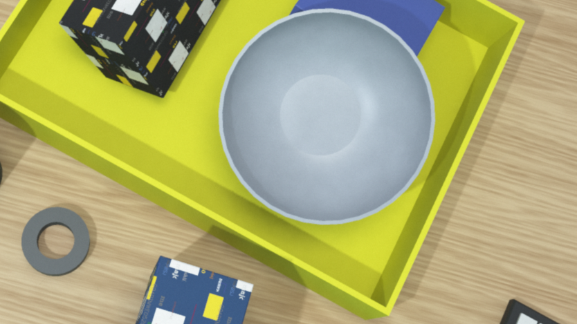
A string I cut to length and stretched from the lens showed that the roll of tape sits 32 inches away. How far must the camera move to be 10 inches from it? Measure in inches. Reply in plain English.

It works out to 22 inches.

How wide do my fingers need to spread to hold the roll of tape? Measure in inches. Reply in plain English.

2.2 inches

